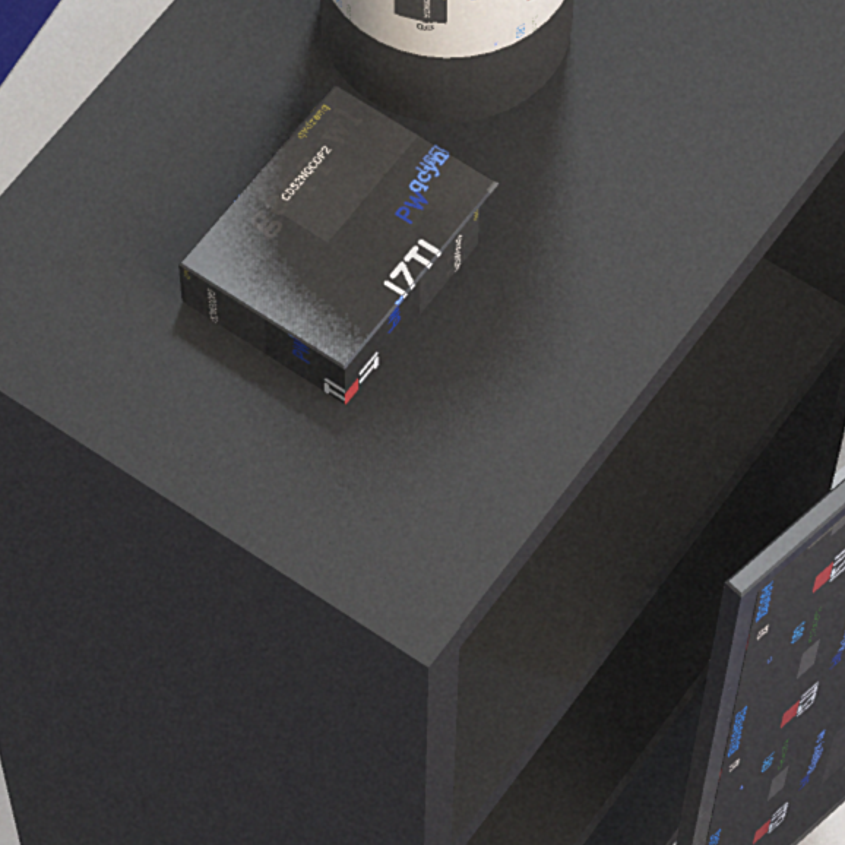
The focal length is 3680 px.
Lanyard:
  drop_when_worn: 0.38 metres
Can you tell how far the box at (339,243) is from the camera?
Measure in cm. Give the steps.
Physical span ~ 9.0 cm
Endpoints: (253, 344), (423, 139)
Span in pixels = sqrt((423 - 253)**2 + (344 - 139)**2) = 266 px
Distance = focal length * physical span / span in pixels = 3680 * 9.0 / 266 = 124.5 cm
